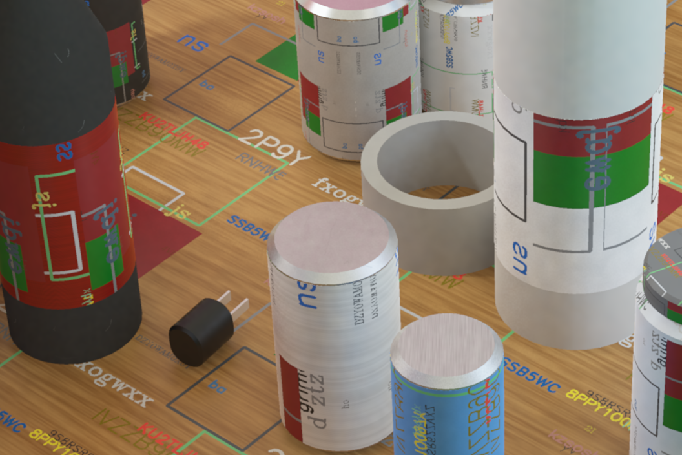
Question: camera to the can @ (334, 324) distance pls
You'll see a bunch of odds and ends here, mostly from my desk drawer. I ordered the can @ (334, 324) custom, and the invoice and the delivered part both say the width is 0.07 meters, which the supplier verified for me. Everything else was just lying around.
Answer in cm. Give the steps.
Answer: Physical span = 7.0 cm (from the question)
Opposite edges: (273, 329), (400, 324)
Span in pixels = sqrt((400 - 273)**2 + (329 - 324)**2) = 127 px
Focal length ~ 2410 px
Distance = focal length * physical span / span in pixels = 2410 * 7.0 / 127 = 132.8 cm
